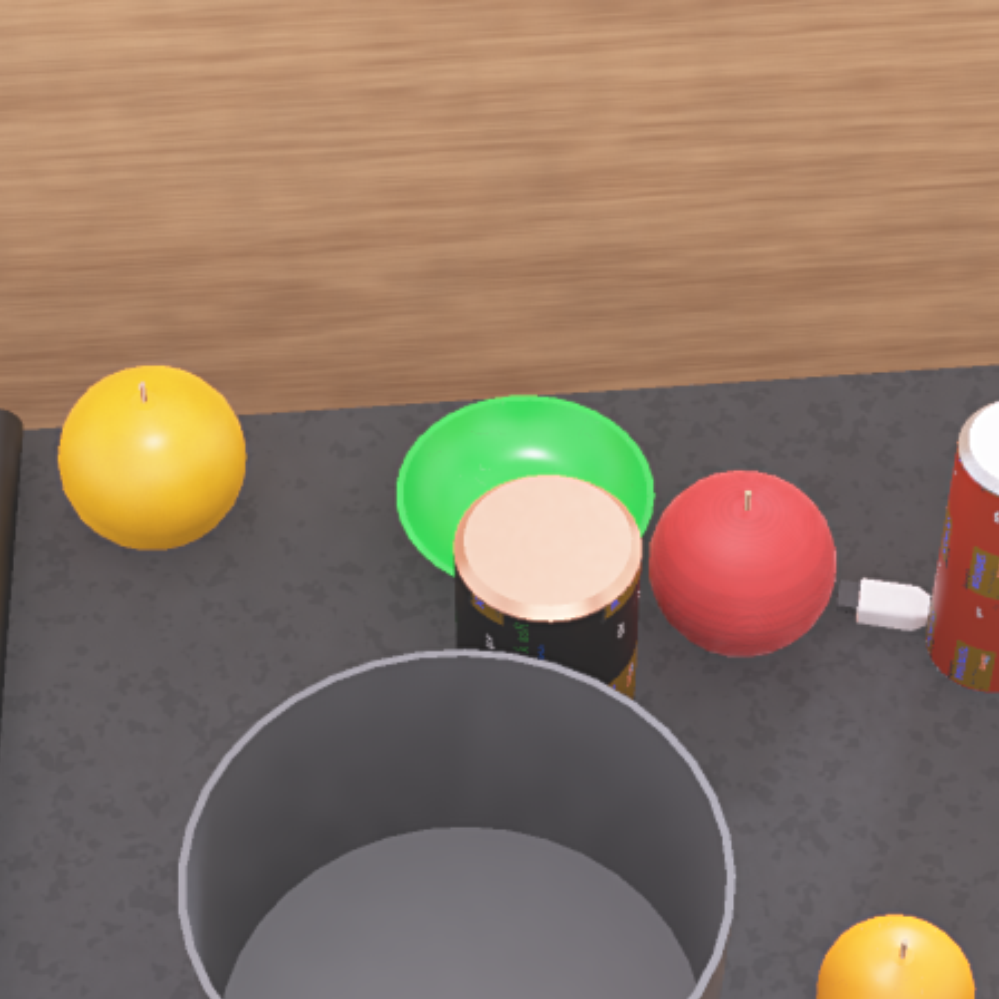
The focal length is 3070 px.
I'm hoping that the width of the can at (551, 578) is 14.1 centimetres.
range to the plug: 130.8 centimetres
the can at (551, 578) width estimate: 7.1 centimetres
